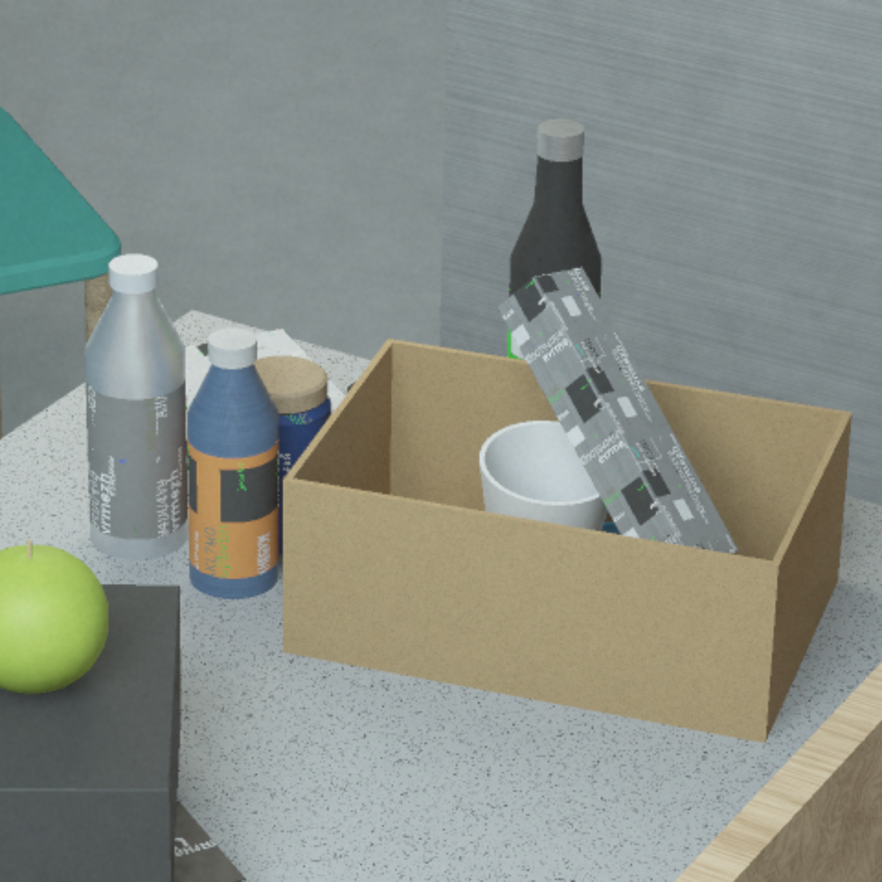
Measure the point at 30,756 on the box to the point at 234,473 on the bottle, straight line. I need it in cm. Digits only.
37
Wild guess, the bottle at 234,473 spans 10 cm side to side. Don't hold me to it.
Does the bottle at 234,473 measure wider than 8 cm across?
No
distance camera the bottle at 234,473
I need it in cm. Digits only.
228
